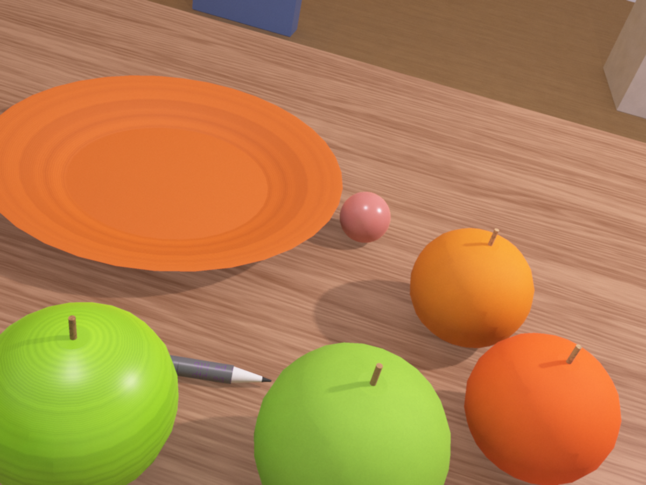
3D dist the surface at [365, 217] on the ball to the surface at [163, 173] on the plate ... 14.3 centimetres
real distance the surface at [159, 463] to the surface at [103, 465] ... 5.6 centimetres
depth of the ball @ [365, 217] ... 40 centimetres
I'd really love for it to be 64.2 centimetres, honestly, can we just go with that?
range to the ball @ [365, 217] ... 40 centimetres
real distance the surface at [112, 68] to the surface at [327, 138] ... 19.8 centimetres
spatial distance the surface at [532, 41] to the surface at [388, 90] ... 274.7 centimetres
